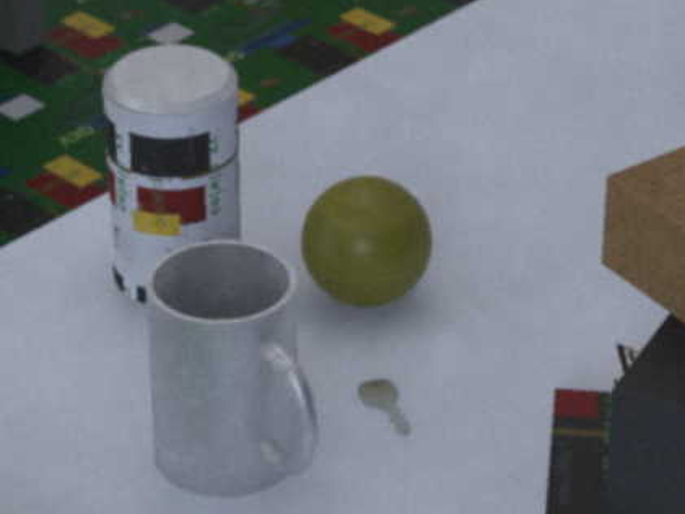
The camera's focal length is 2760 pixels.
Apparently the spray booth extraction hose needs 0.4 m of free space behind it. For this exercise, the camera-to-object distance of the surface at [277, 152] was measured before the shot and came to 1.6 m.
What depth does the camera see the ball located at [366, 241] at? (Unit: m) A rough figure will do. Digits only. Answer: 1.4
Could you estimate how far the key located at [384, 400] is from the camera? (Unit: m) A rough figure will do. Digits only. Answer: 1.4
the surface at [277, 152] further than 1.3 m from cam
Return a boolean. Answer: true
